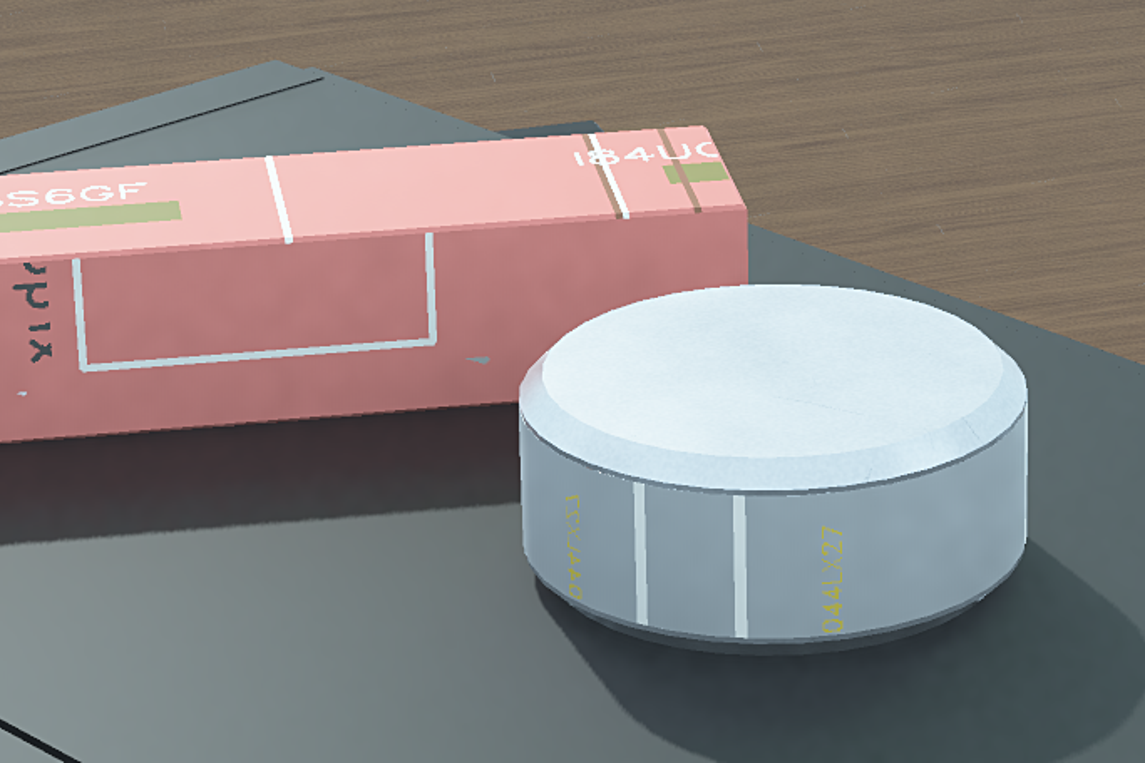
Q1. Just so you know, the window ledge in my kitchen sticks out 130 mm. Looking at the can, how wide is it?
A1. 84 mm

